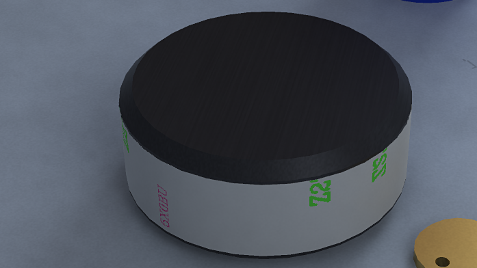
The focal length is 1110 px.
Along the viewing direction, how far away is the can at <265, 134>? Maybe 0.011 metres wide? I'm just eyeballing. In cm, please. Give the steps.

True size ≈ 8.0 cm
Edges: (122, 135), (409, 135)
Size in the image = 409 - 122 = 287 px
Depth = focal length * true size / size in the image = 1110 * 8.0 / 287 = 30.9 cm
